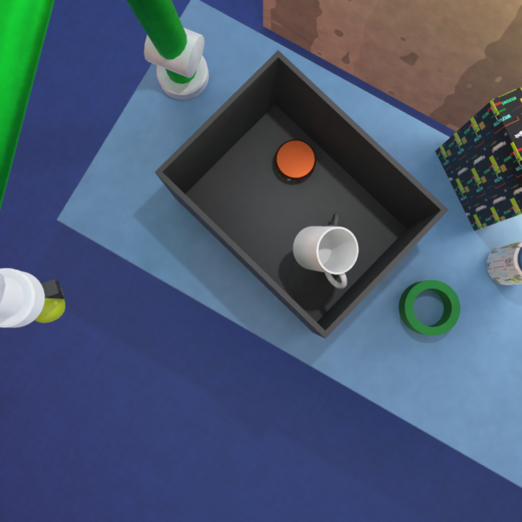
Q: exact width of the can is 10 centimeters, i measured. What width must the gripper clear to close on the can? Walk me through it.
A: Physical size ~ 10.0 cm, as given
Answer: 10.0 cm
